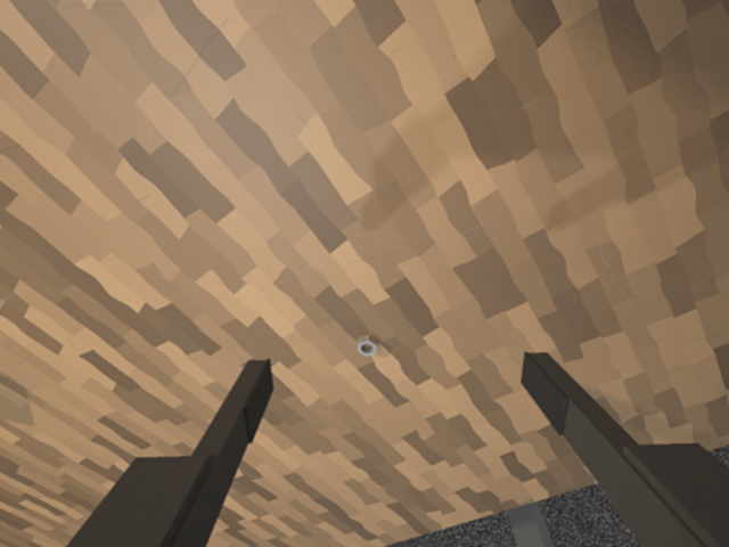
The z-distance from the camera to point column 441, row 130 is 0.177 m.
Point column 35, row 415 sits 0.304 m from the camera.
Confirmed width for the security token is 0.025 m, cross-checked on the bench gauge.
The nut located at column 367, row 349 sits 0.247 m from the camera.
